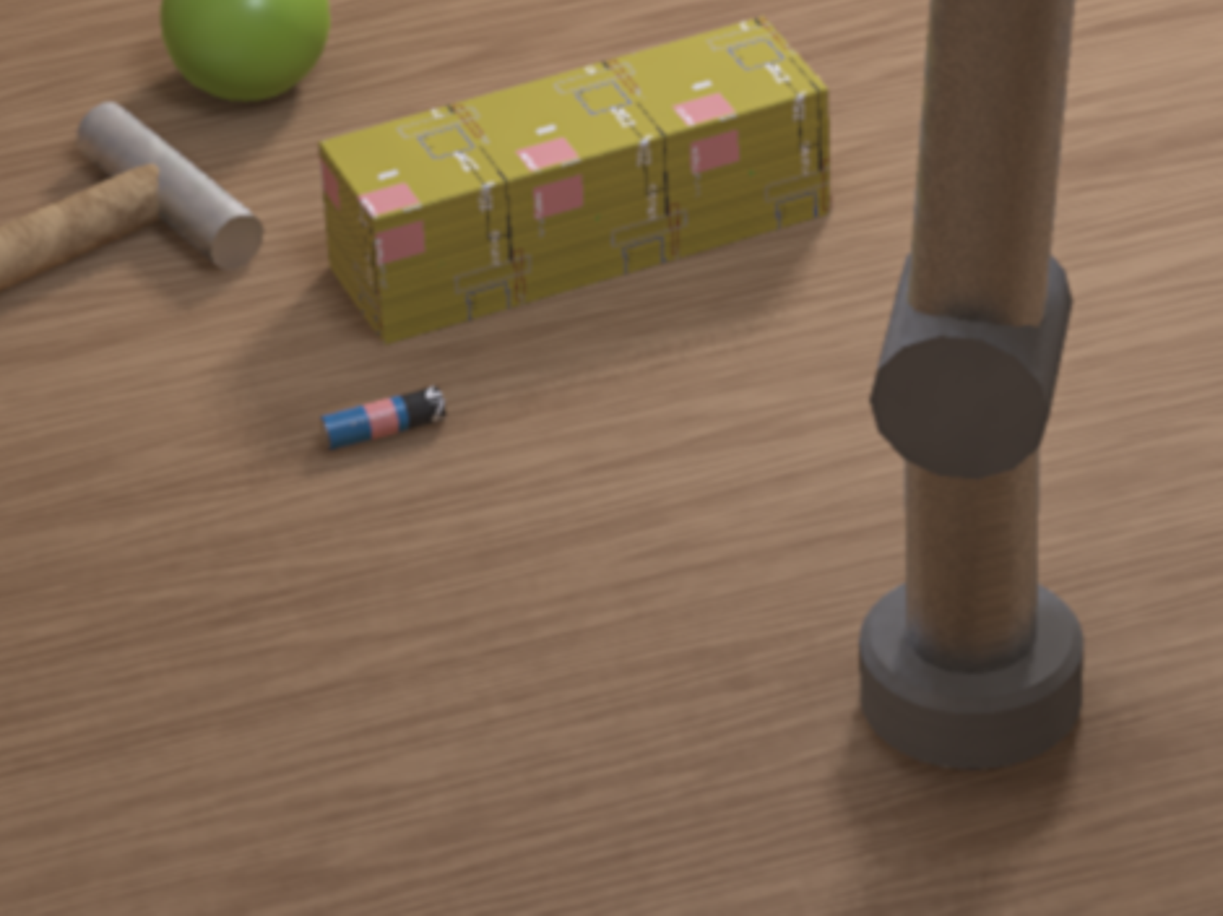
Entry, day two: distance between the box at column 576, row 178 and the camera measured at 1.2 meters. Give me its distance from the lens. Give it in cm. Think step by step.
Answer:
Distance ~ 120.0 cm (as stated)
So the depth is 120.0 cm.
